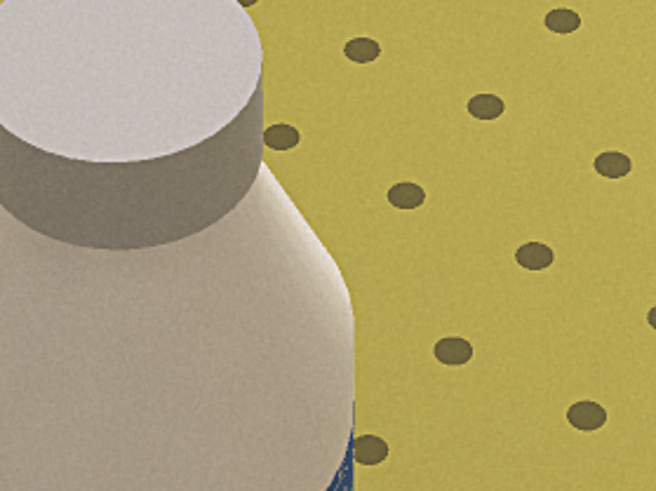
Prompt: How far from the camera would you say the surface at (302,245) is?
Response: Close to 46 centimeters.

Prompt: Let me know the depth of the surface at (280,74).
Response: Looks like 63.3 centimeters.

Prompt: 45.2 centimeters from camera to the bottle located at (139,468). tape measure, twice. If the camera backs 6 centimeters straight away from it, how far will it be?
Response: It works out to 51.2 centimeters.

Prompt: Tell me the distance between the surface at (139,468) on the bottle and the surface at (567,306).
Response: Straight line: 15.9 centimeters.

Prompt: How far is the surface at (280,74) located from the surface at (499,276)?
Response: 5.2 centimeters

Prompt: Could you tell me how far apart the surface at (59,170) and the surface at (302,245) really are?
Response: 3.9 centimeters

